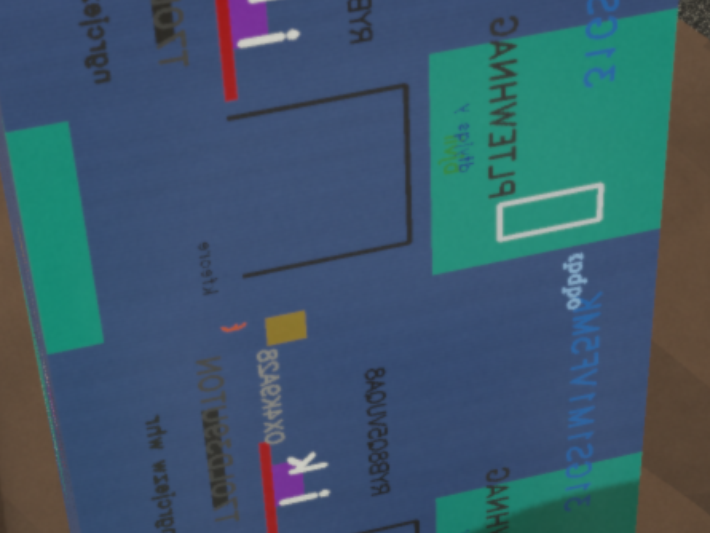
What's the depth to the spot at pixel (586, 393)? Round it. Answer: About 25cm from the camera.
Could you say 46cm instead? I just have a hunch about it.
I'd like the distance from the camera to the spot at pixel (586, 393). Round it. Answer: That's 25cm.
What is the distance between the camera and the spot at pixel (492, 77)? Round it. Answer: It's roughly 22cm from the lens.
